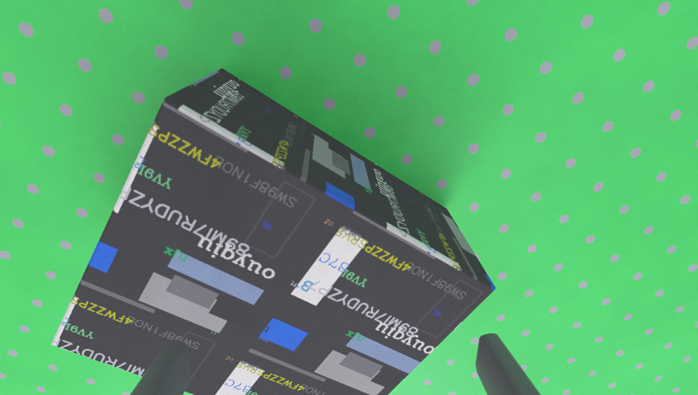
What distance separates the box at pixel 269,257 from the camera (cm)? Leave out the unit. 12.8
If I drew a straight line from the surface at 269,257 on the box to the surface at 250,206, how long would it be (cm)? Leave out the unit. 2
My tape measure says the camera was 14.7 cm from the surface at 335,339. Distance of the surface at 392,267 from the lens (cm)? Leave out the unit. 13.3
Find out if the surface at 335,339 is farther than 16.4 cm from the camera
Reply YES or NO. NO
